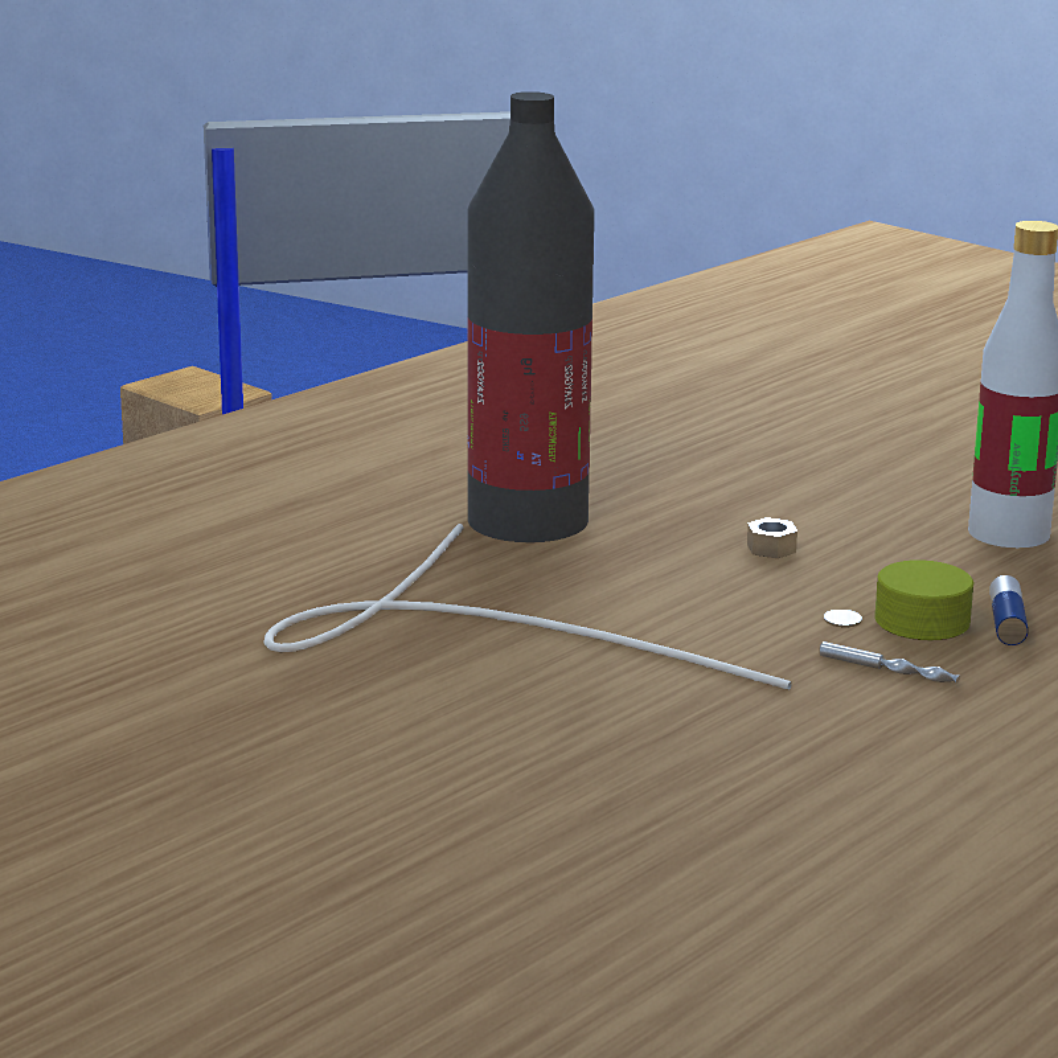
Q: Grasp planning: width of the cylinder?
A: about 0.2ft
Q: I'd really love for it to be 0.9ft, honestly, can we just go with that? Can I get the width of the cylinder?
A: about 0.2ft
